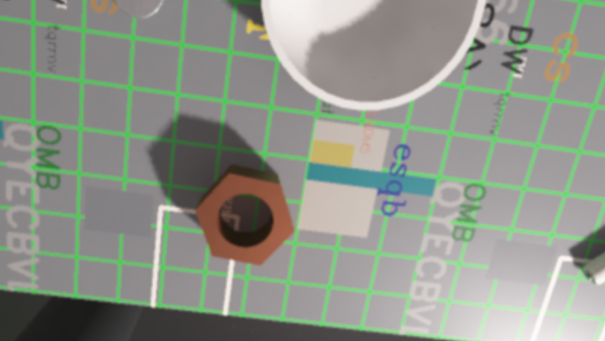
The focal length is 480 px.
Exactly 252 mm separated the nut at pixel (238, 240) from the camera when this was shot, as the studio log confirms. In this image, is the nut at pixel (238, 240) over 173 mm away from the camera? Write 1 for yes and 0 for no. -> 1
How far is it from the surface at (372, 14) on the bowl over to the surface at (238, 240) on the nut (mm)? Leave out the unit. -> 132
